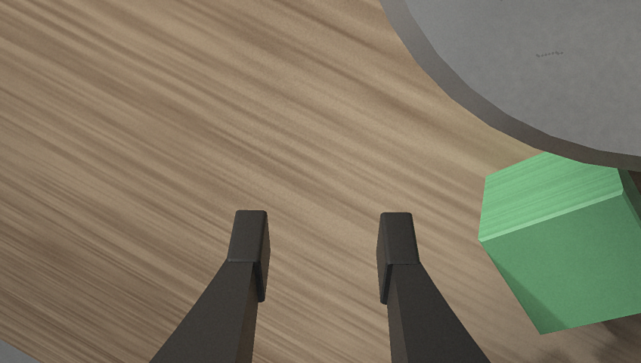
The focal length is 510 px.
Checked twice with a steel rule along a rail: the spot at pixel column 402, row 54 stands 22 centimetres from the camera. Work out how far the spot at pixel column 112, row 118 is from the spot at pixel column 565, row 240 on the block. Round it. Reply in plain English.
The Euclidean distance from the spot at pixel column 565, row 240 on the block to the spot at pixel column 112, row 118 measures 24 centimetres.
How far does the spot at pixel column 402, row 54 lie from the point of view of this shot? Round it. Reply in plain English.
The spot at pixel column 402, row 54 is at a depth of 22 centimetres.
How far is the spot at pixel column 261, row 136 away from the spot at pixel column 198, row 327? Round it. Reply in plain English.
Measured point to point, the spot at pixel column 261, row 136 and the spot at pixel column 198, row 327 are 14 centimetres apart.
